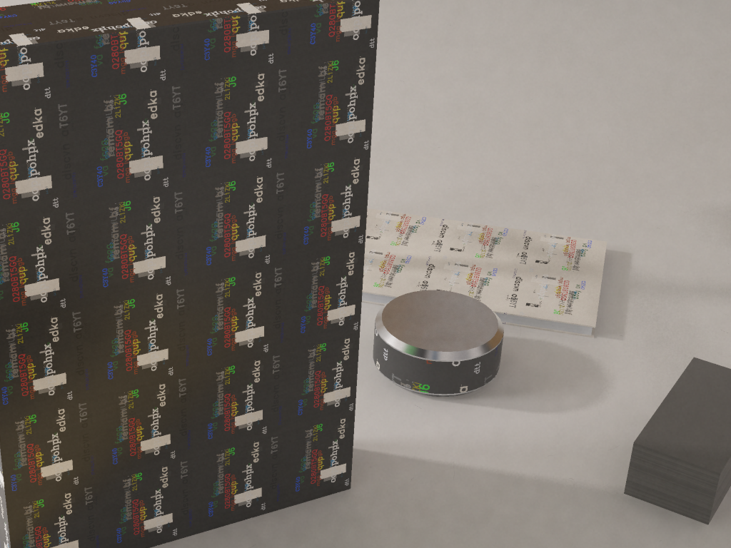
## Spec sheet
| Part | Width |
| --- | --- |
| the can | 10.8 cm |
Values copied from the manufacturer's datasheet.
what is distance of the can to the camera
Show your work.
True size ≈ 10.8 cm (as stated)
Edges: (374, 339), (501, 347)
Size in the image = √((501 - 374)² + (347 - 339)²) = 127 px
Focal length ≈ 1390 px
Depth = focal length · true size / size in the image = 1390 · 10.8 / 127 = 118.2 cm
